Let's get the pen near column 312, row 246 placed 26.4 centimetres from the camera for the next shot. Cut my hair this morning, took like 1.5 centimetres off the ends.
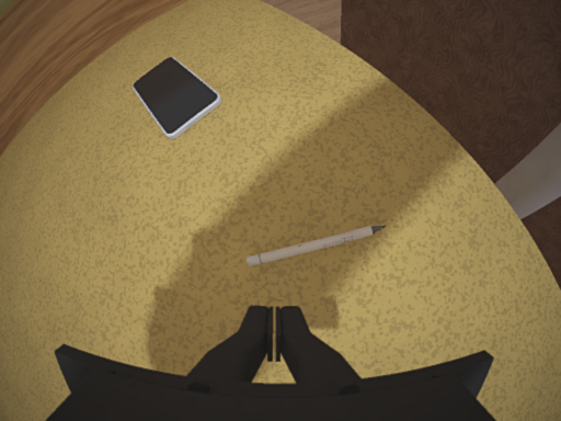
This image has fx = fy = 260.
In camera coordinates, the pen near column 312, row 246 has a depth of 18 centimetres.
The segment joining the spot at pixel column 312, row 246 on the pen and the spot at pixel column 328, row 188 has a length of 5 centimetres.
